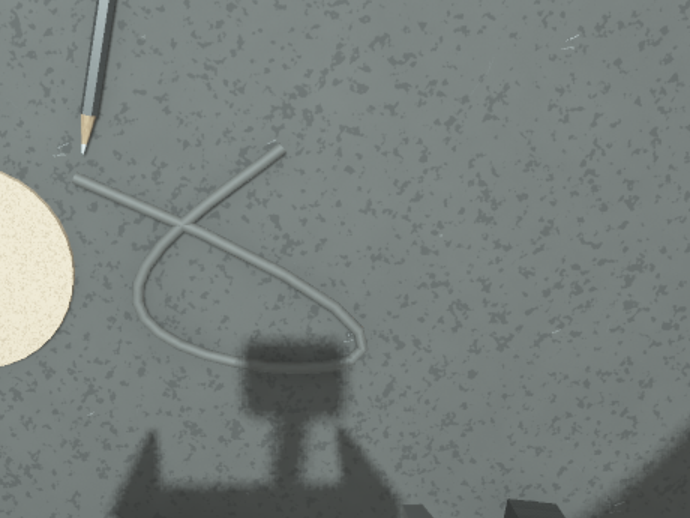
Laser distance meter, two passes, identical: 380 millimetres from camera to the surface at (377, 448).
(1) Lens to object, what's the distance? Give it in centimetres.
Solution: 38
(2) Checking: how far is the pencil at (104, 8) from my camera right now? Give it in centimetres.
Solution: 30.4
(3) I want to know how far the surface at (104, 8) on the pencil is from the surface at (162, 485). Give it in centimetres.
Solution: 23.8
